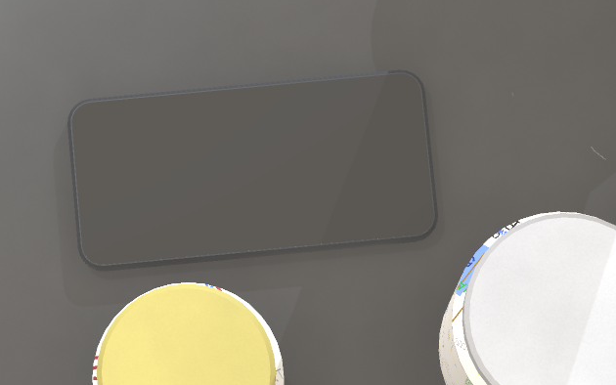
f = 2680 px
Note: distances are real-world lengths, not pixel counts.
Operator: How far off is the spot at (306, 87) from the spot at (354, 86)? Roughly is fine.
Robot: 2 cm
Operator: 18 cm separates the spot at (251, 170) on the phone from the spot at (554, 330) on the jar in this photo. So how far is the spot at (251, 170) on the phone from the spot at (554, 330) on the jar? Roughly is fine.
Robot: 18 cm
